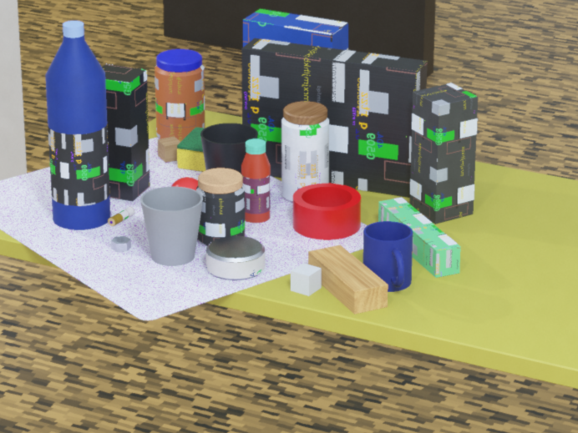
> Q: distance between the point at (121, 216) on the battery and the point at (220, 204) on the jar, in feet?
It comes to 0.6 feet.
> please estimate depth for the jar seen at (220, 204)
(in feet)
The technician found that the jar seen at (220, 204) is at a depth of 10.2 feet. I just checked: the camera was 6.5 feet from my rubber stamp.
Using the given value, 10.2 feet.
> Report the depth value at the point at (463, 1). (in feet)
21.8 feet from the camera.
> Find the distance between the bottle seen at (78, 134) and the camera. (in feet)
That's 10.3 feet.
